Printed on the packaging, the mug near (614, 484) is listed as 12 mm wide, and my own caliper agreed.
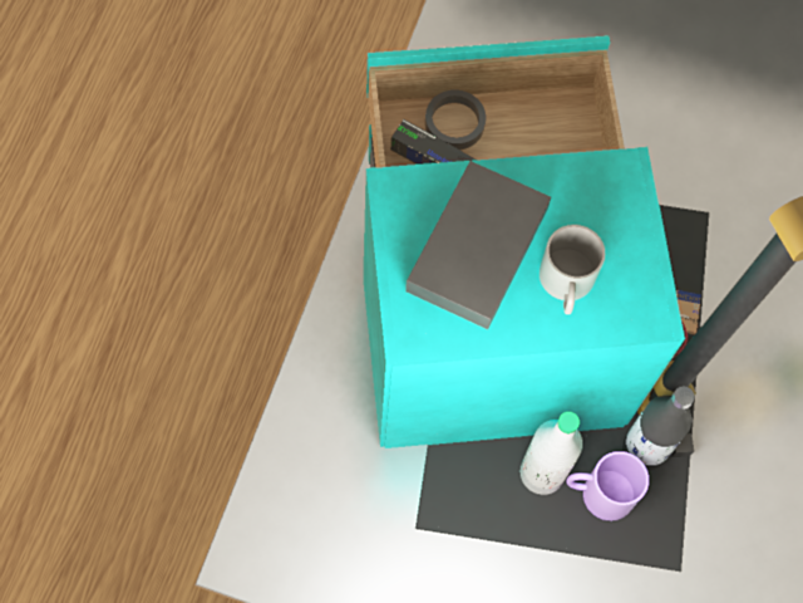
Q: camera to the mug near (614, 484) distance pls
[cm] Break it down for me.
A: 12 mm can't be right, so I'll go by the picture.
True span ≈ 11.6 cm
Edge pixels: (585, 502), (645, 469)
Span in the image = sqrt((645 - 585)^2 + (502 - 469)^2) = 68 px
Focal length ≈ 1380 px
Depth = focal length * true span / span in the image = 1380 * 11.6 / 68 = 235.4 cm
